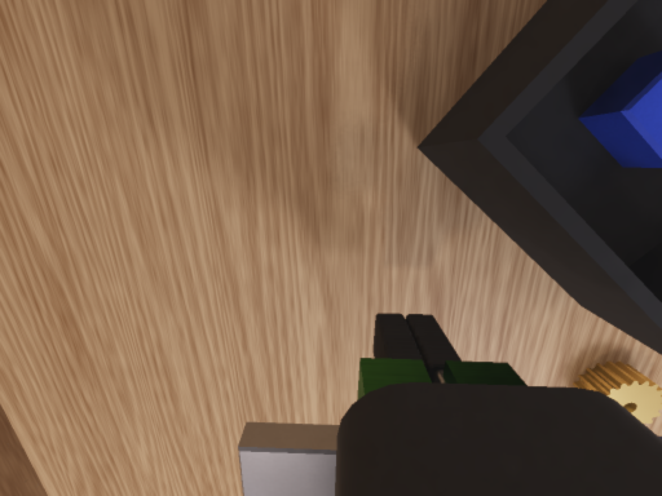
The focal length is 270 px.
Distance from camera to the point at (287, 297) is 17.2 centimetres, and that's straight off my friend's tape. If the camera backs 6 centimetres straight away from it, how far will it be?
That would be 23.2 centimetres.
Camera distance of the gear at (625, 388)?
The depth is 16.6 centimetres.
